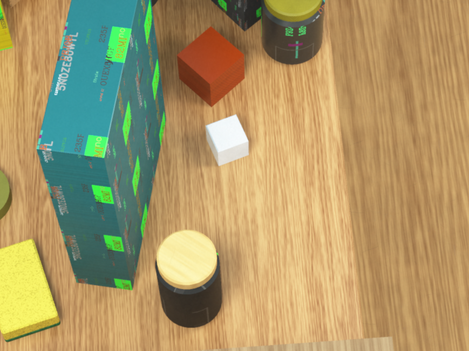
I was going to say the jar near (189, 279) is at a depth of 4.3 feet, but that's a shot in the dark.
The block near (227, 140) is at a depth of 5.3 feet.
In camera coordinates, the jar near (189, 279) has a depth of 4.8 feet.
